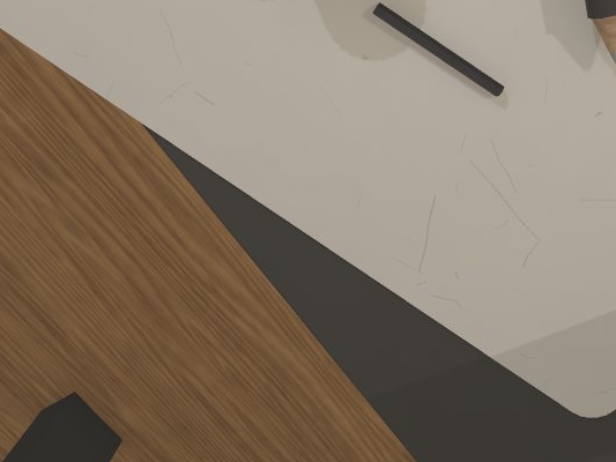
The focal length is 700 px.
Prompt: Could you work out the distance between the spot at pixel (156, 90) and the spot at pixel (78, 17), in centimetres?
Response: Measured point to point, the spot at pixel (156, 90) and the spot at pixel (78, 17) are 4.6 centimeters apart.

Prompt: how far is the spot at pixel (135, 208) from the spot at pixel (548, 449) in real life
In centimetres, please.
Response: A straight line from the spot at pixel (548, 449) to the spot at pixel (135, 208) would be 99.9 centimeters long.

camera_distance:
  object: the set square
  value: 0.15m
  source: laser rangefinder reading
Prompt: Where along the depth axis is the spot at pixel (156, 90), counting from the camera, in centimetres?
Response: The spot at pixel (156, 90) has a depth from the camera of 32.6 centimeters.

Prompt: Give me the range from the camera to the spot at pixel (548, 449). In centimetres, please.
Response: Seen from the camera, the spot at pixel (548, 449) lies at a depth of 38.3 centimeters.

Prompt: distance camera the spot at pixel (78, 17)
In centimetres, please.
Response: Along the camera's viewing axis, the spot at pixel (78, 17) is 31.7 centimeters out.

